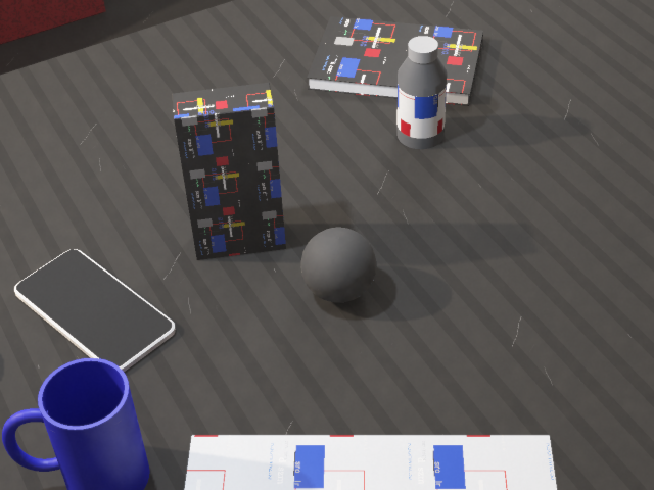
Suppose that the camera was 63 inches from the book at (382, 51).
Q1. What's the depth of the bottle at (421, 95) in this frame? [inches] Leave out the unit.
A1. 55.7

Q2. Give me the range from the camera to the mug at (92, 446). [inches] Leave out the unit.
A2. 40.5

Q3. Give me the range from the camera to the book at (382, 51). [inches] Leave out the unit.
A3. 63

